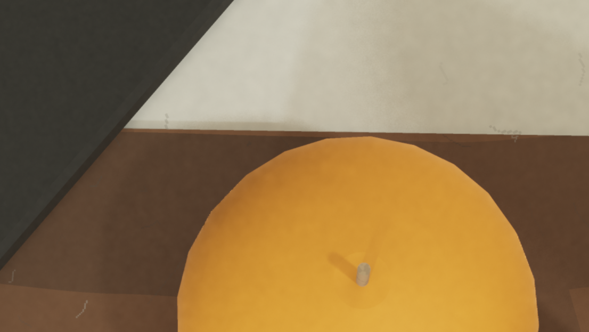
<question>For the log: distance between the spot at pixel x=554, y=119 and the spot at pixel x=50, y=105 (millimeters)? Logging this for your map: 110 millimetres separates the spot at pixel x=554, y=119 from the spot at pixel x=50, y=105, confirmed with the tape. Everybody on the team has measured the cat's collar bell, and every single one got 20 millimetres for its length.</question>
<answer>A straight line from the spot at pixel x=554, y=119 to the spot at pixel x=50, y=105 would be 110 millimetres long.</answer>
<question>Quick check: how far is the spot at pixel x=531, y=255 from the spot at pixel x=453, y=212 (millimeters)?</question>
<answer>In the real scene, the spot at pixel x=531, y=255 and the spot at pixel x=453, y=212 are separated by 61 millimetres, point to point.</answer>
